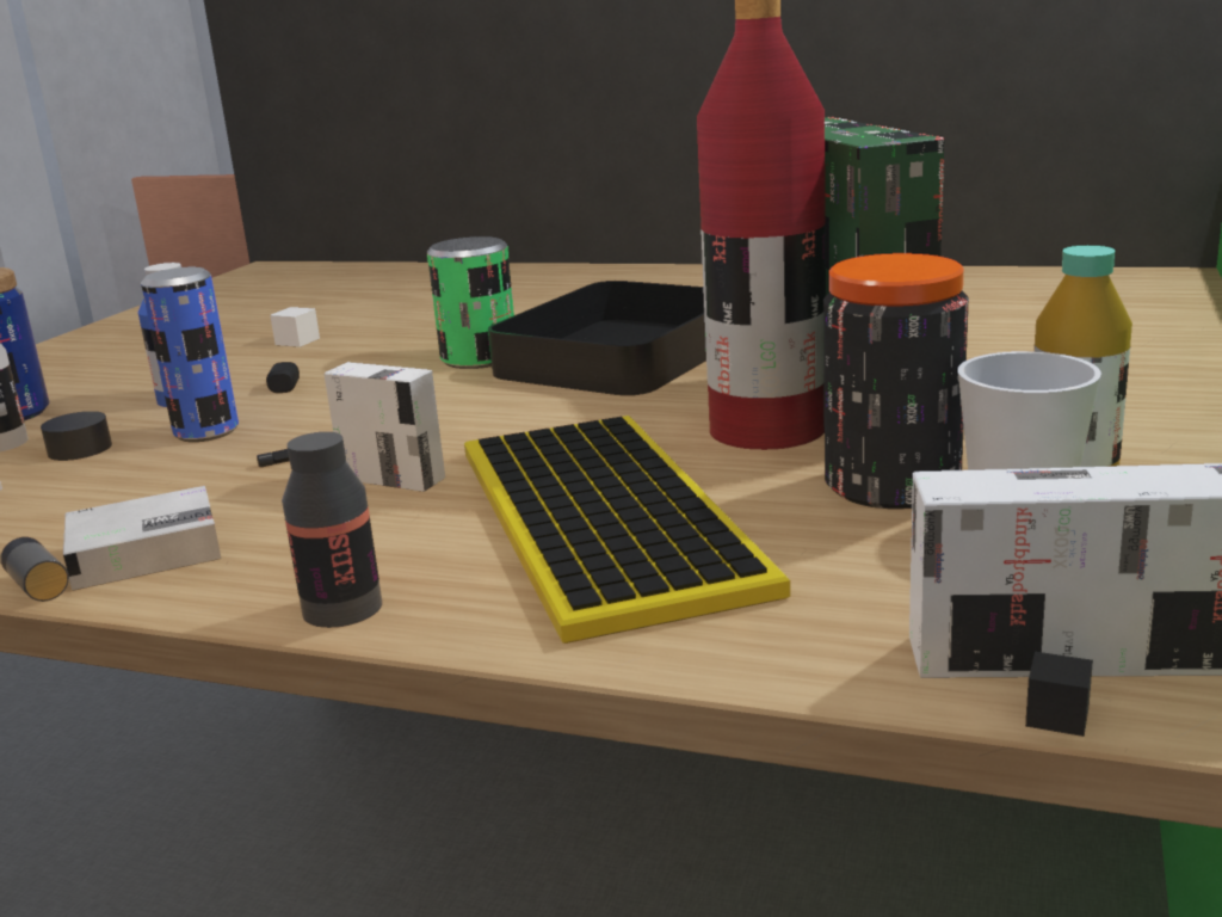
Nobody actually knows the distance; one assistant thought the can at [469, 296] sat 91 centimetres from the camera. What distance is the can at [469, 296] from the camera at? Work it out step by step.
Physical size ≈ 12.0 cm
Opposite edges: (466, 237), (479, 368)
Apparent size = sqrt((479 - 466)^2 + (368 - 237)^2) = 132 px
Focal length ≈ 1220 px
Distance = focal length * physical size / apparent size = 1220 * 12.0 / 132 = 110.9 cm
